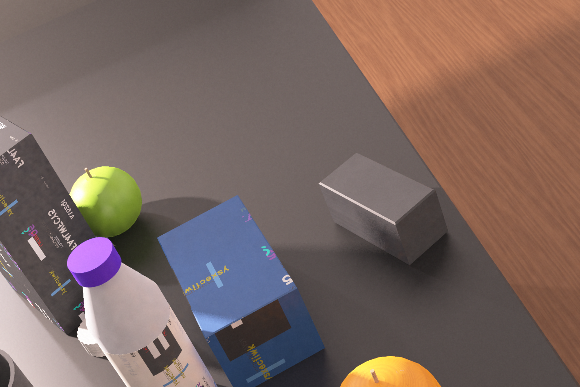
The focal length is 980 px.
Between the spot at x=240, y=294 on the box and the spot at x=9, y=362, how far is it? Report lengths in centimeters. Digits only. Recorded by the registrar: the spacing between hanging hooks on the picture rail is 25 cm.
16

